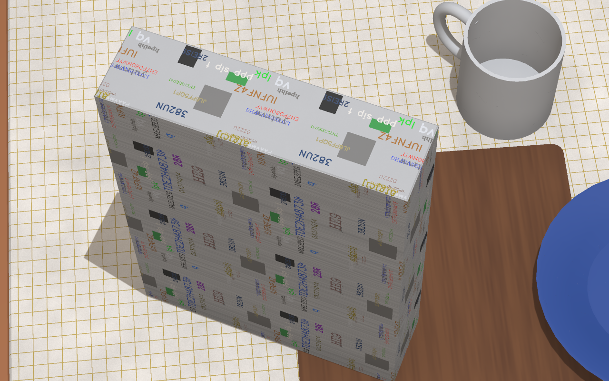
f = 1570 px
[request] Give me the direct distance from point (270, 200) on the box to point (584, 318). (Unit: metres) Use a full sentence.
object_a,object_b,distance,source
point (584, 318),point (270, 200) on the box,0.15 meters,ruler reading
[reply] As the crow flies, point (270, 200) on the box to point (584, 318) is 0.15 meters.
